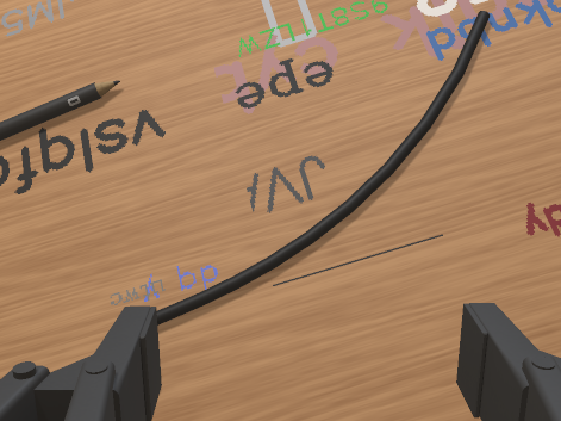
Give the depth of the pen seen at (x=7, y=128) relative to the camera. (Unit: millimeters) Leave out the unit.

273

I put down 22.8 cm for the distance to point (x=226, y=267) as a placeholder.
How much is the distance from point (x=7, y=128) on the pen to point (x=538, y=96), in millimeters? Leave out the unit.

220

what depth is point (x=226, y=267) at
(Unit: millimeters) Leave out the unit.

241

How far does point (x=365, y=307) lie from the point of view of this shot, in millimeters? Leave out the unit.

228

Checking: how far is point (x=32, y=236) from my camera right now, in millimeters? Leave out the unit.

257

